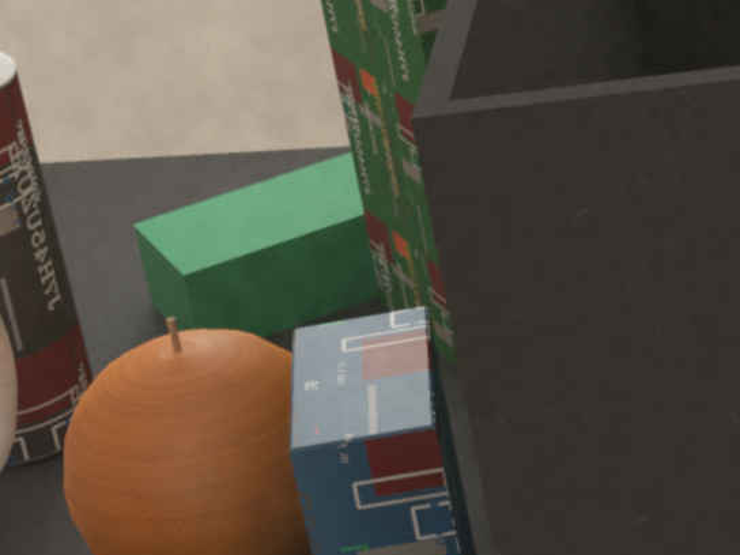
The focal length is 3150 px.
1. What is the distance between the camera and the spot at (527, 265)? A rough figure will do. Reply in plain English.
It's 0.67 m away.
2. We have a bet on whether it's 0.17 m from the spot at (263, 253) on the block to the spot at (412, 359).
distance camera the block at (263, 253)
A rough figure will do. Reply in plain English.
Its depth is about 1.09 m.
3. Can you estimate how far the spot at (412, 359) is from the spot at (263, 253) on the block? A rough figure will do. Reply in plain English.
Estimated: 0.24 m.
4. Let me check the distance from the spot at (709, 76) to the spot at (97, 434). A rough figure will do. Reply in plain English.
About 0.31 m.
